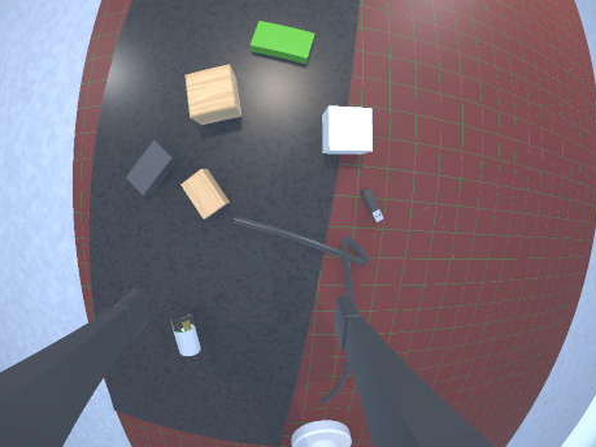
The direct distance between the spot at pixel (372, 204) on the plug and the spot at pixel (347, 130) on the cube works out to 8.1 cm.
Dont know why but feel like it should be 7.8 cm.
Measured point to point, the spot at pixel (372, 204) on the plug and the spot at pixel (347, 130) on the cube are 8.1 cm apart.
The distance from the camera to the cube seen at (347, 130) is 23.5 cm.
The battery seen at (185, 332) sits 27.3 cm from the camera.
